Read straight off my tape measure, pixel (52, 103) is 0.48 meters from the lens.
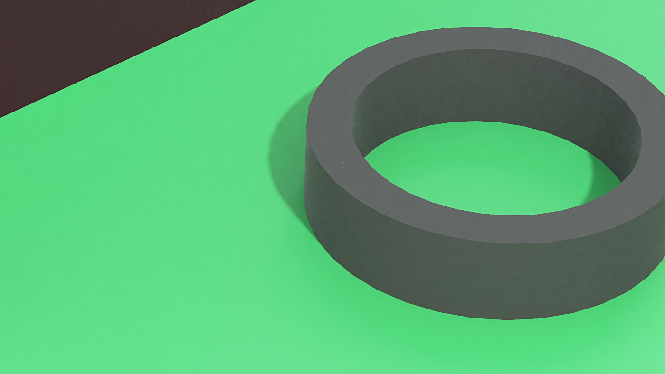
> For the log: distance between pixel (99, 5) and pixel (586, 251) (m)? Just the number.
0.438
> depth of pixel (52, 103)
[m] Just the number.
0.48
